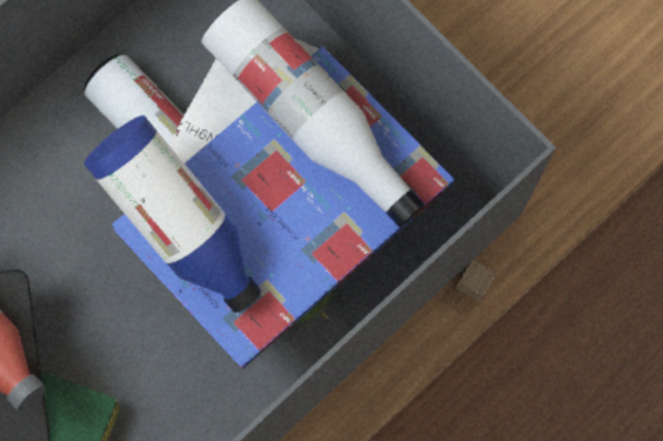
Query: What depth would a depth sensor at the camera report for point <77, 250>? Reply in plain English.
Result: Along the camera's viewing axis, point <77, 250> is 5.5 feet out.
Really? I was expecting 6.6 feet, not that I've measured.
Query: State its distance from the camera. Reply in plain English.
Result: Point <77, 250> is at a depth of 5.5 feet.
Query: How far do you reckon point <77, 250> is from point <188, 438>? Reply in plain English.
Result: Measured point to point, point <77, 250> and point <188, 438> are 0.7 feet apart.
